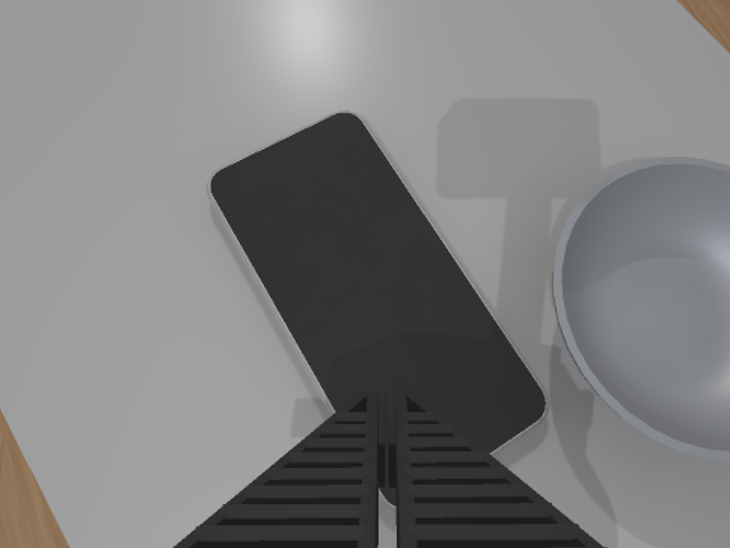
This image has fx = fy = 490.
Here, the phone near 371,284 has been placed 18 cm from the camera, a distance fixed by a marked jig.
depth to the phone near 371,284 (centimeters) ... 18
